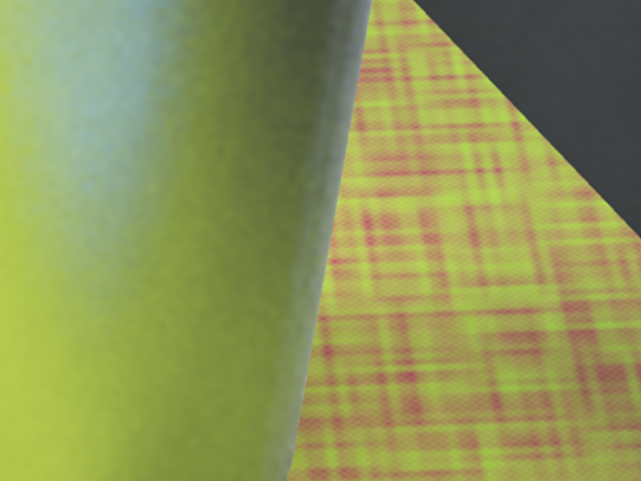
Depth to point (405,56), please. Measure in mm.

516

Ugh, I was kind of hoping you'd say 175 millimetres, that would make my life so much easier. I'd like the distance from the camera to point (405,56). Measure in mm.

516

